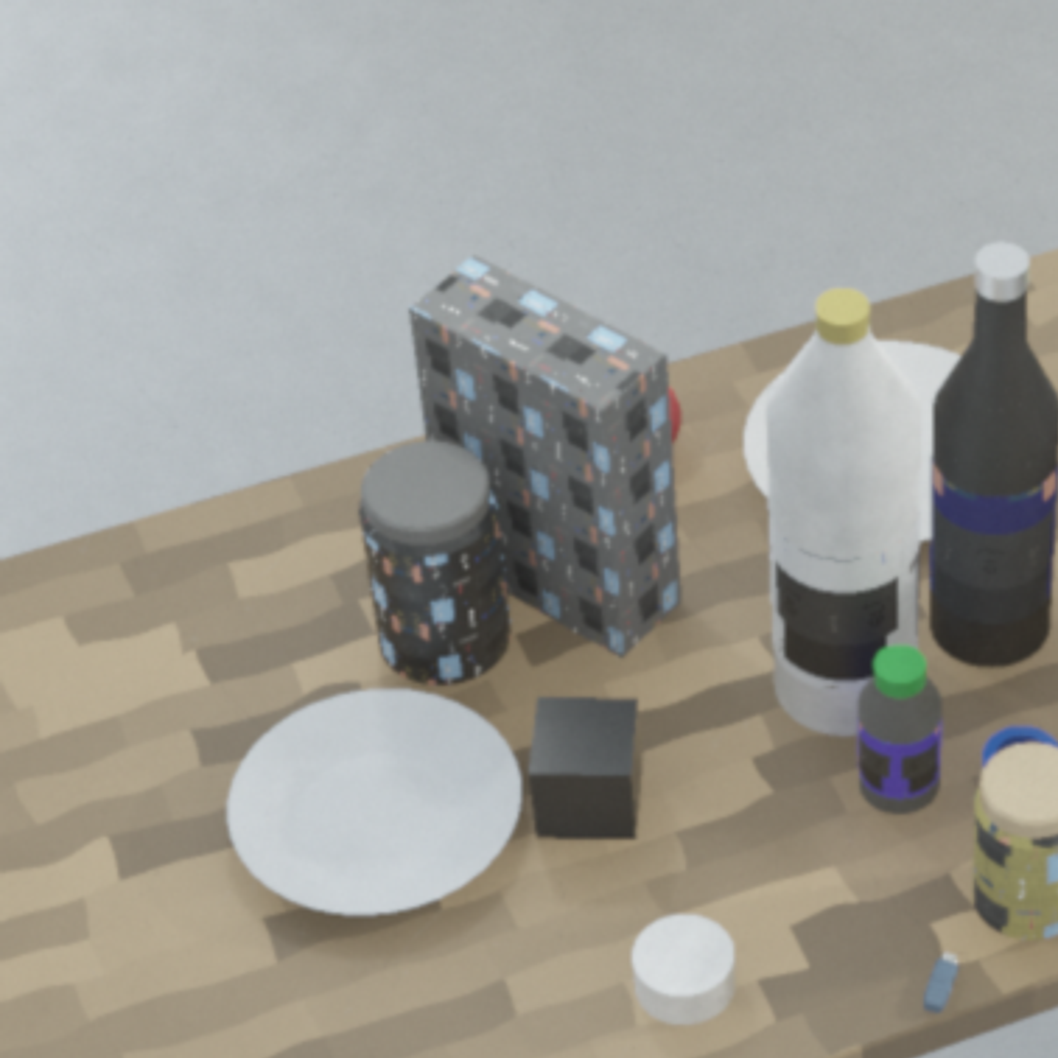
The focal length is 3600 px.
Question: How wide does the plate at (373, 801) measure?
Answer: Around 17cm

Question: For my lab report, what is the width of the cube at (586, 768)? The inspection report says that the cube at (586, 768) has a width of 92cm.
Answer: That 92cm doesn't fit this picture. I'd estimate 6cm.

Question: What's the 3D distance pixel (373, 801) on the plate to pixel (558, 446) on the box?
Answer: Around 24cm

